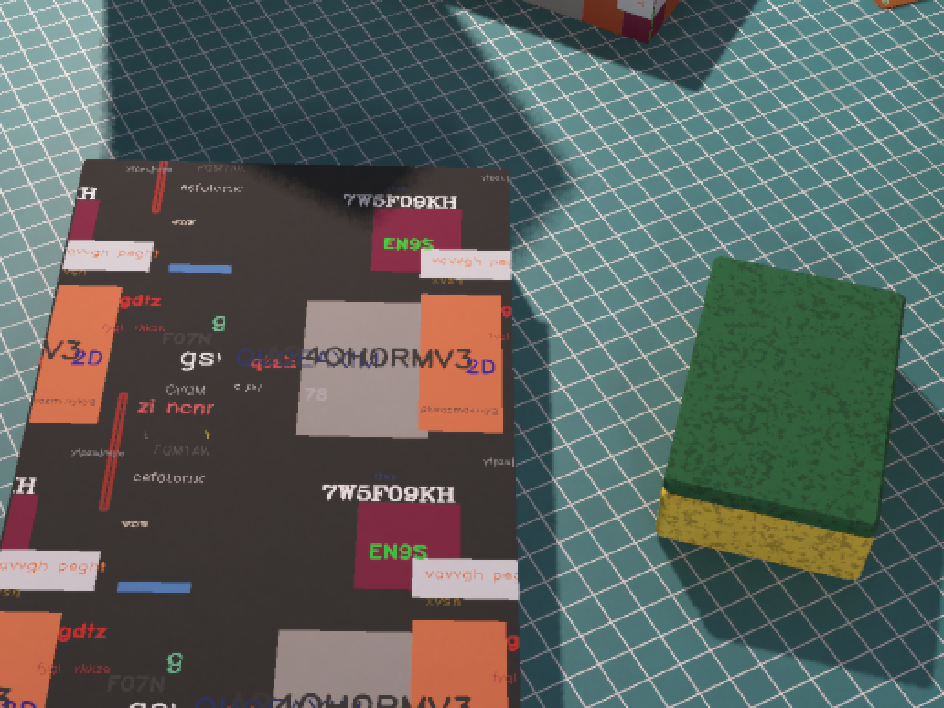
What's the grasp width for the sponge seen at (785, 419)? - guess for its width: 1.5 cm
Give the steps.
Depth ≈ 47.6 cm
Edge pixels: (683, 397), (887, 438)
Apparent size = √((887 - 683)² + (438 - 397)²) = 208 px
Focal length ≈ 1730 px
Real size = depth × apparent size / focal length = 47.6 × 208 / 1730 = 5.7 cm
